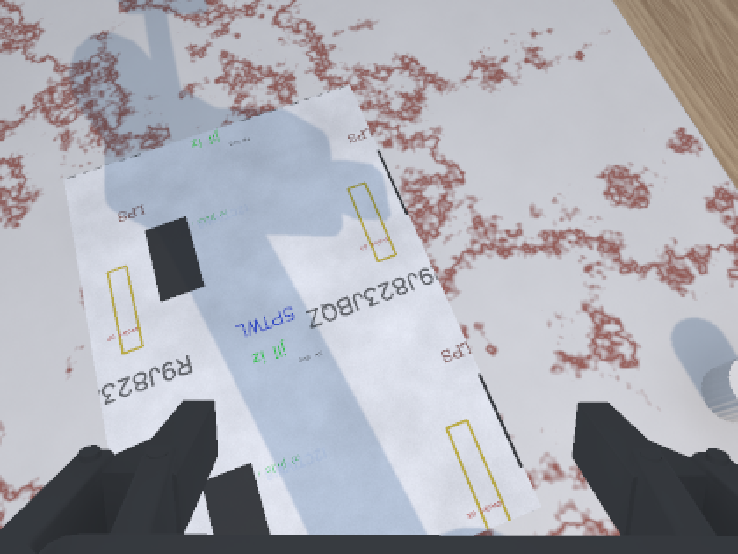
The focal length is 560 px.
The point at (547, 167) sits 37 cm from the camera.
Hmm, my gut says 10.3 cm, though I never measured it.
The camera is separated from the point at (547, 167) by 37 cm.
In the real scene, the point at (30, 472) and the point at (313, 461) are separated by 15.7 cm, point to point.
